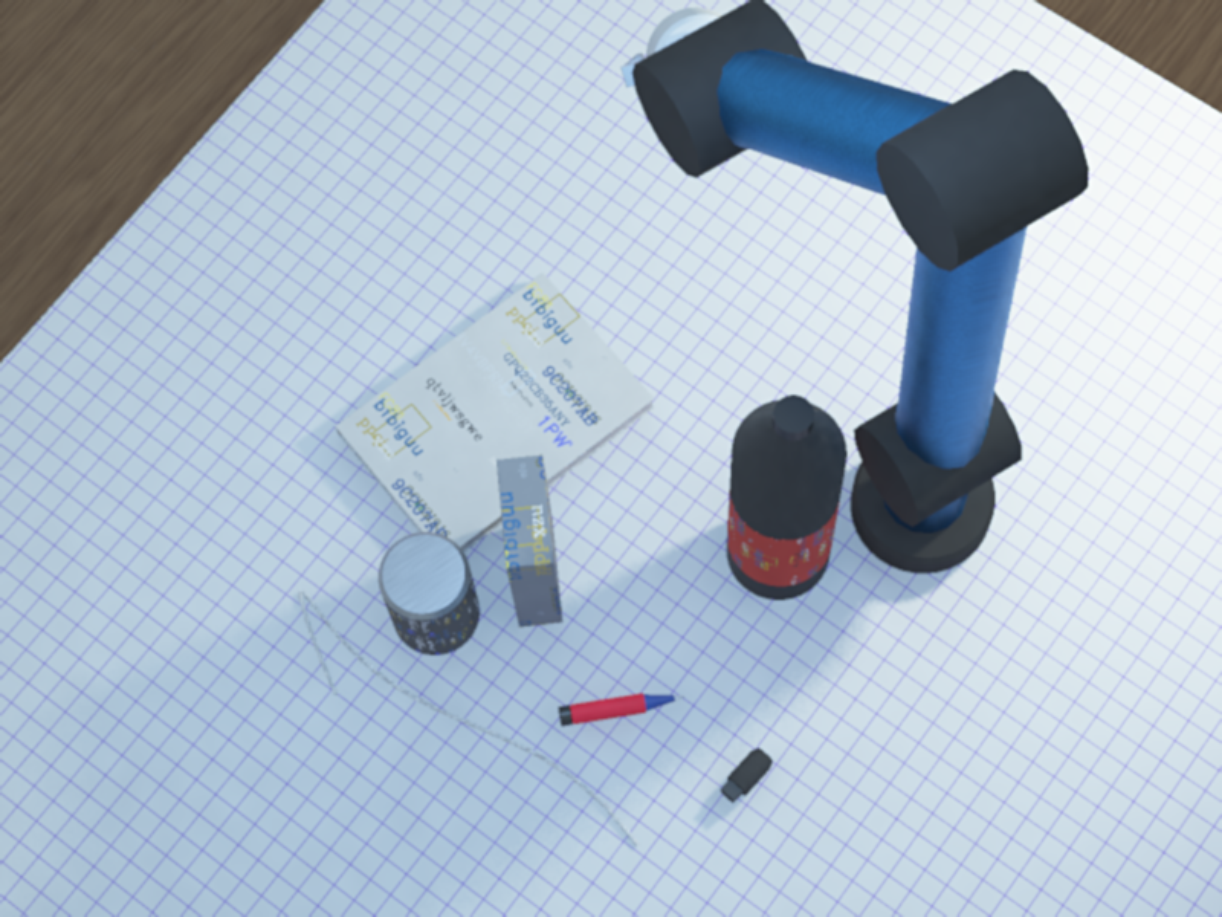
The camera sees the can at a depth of 1.93 m.
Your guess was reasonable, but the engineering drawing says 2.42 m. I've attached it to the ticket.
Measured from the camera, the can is 2.42 m away.
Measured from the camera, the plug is 2.46 m away.
